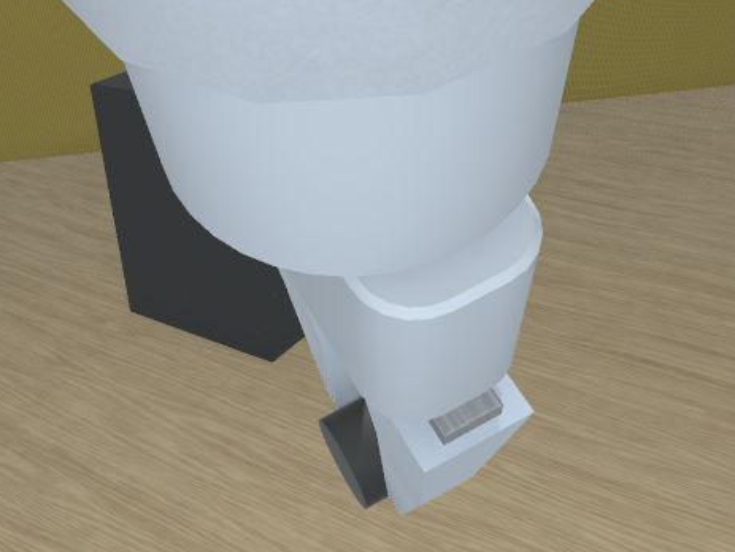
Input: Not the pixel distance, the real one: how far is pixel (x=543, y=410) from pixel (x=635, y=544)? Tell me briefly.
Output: Measured point to point, pixel (x=543, y=410) and pixel (x=635, y=544) are 39.5 cm apart.
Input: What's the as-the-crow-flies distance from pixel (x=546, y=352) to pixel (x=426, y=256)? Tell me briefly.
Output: In the real scene, pixel (x=546, y=352) and pixel (x=426, y=256) are separated by 201.1 cm, point to point.
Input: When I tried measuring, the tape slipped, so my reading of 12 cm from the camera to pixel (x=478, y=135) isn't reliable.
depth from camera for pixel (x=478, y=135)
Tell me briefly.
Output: The depth of pixel (x=478, y=135) is 12.1 cm.
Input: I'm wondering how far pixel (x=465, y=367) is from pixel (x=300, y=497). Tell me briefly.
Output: The 3D distance between pixel (x=300, y=497) and pixel (x=465, y=367) comes to 158.3 cm.
